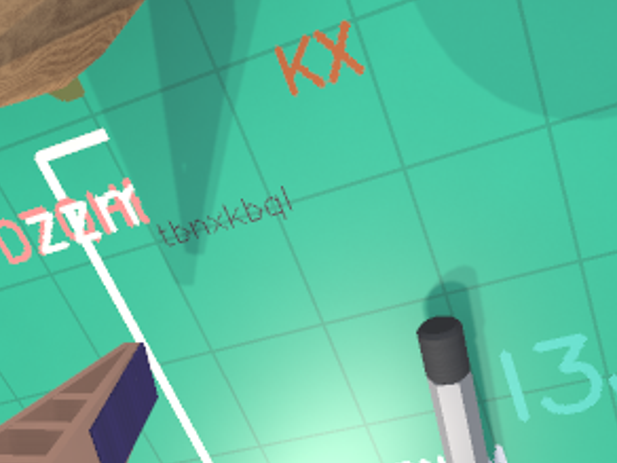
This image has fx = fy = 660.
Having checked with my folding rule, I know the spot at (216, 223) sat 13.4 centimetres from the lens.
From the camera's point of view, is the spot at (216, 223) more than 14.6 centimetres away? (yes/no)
No
